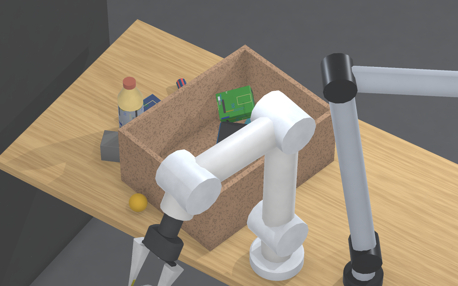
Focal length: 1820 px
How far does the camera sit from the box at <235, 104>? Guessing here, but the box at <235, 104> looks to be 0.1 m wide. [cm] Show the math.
True size ≈ 8.6 cm
Endpoints: (218, 109), (254, 100)
Size in pixels = sqrt((254 - 218)^2 + (109 - 100)^2) = 37 px
Distance = focal length * true size / size in pixels = 1820 * 8.6 / 37 = 423.0 cm
